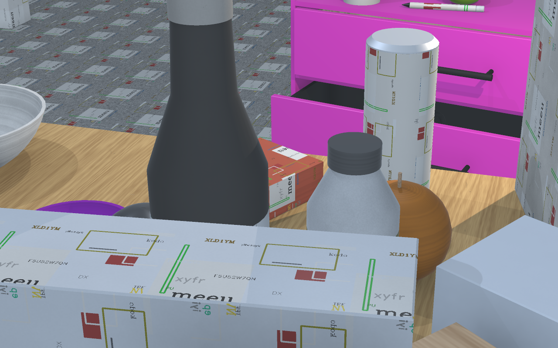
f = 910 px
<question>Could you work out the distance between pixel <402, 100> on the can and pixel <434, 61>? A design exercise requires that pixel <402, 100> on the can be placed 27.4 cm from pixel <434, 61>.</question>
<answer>3.6 cm.</answer>
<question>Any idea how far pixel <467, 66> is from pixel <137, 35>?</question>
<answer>253.6 cm.</answer>
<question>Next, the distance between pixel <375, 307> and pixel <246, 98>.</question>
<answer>283.4 cm.</answer>
